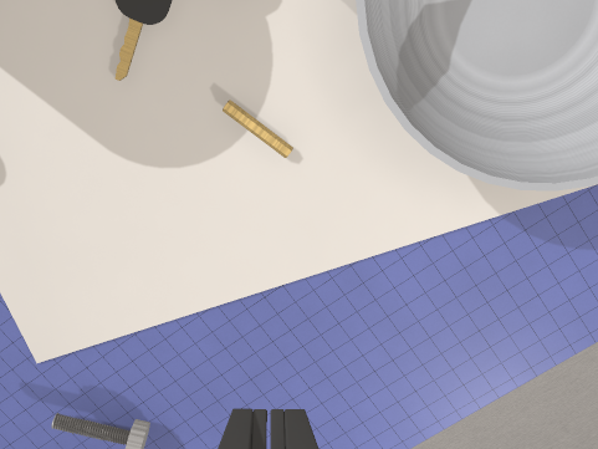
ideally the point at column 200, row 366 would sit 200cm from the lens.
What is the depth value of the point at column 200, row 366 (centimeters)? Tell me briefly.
Somewhere near 26.2cm.
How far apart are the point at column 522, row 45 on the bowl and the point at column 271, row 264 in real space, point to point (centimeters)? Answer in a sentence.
It comes to 14.6cm.
